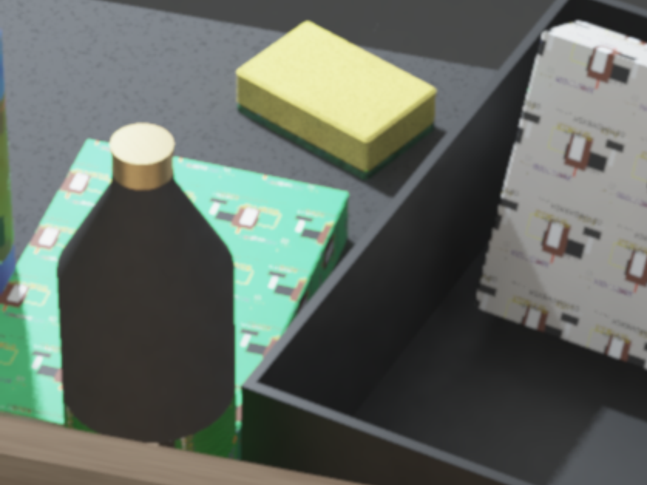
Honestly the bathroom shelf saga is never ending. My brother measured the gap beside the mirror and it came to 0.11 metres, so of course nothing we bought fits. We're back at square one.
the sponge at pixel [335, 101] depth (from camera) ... 2.28 metres
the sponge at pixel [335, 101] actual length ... 0.11 metres
